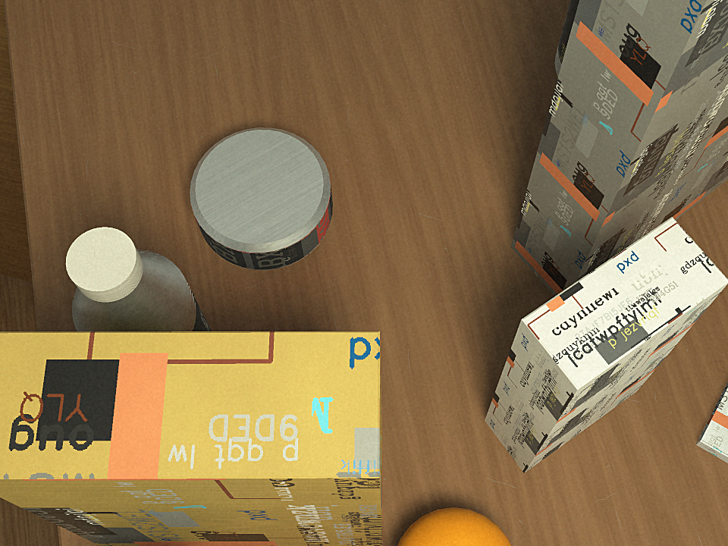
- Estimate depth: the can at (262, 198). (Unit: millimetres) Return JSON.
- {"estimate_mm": 601}
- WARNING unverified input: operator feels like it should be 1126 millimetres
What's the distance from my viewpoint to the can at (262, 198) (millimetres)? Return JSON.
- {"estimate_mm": 601}
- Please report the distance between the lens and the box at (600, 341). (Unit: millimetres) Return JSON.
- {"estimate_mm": 415}
